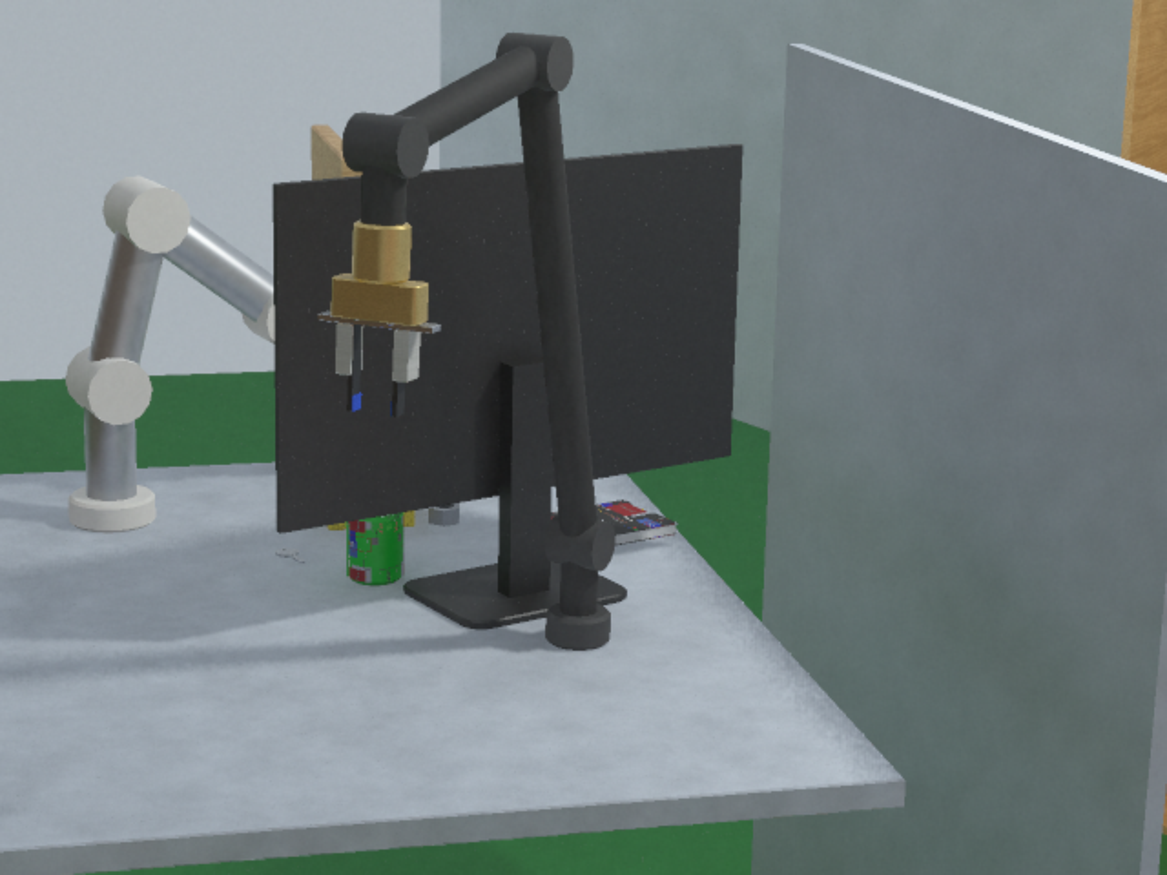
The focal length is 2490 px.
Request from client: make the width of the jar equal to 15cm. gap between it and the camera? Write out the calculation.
True size ≈ 6.5 cm
Edges: (347, 548), (403, 548)
Apparent size = 403 − 347 = 56 px
Distance = focal length × true size / apparent size = 2490 × 6.5 / 56 = 289.0 cm
